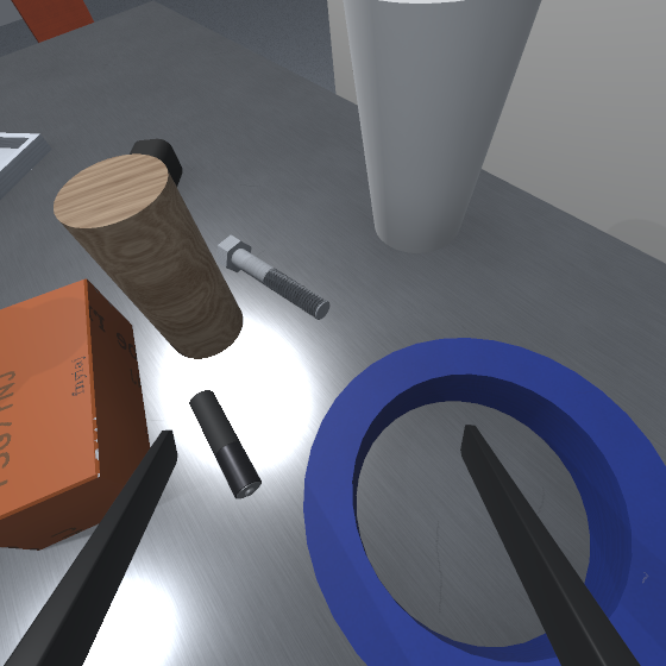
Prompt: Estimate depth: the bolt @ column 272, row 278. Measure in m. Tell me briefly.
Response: 0.181m, roughly.

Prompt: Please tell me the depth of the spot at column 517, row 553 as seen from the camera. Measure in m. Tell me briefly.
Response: Around 0.075m.

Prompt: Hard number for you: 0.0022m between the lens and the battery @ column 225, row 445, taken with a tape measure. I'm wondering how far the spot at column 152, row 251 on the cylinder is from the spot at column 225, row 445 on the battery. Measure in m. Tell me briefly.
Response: ~0.072m

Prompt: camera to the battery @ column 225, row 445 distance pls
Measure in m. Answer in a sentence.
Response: I think there's been a mix-up: it looks like 0.14m, not 0.0022m.

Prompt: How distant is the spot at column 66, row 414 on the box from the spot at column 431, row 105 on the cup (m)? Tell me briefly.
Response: Around 0.159m.

